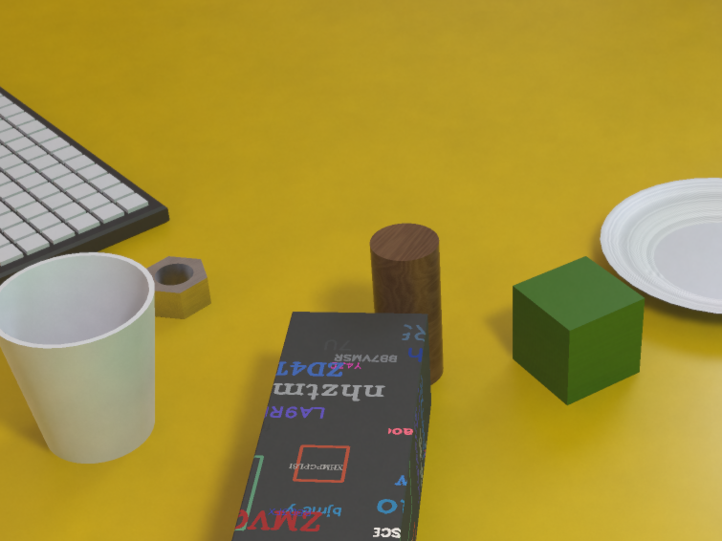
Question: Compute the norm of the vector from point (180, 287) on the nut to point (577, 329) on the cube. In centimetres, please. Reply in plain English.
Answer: Between point (180, 287) on the nut and point (577, 329) on the cube, the distance is 25.7 cm.

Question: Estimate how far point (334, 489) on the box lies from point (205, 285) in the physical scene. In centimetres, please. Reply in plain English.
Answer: Measured point to point, point (334, 489) on the box and point (205, 285) are 26.4 cm apart.

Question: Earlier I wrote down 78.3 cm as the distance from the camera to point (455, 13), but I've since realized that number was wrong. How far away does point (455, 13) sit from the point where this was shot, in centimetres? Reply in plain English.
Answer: Point (455, 13) is at a depth of 121.8 cm.

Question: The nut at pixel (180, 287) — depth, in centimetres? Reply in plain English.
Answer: The nut at pixel (180, 287) sits 84.3 cm from the camera.

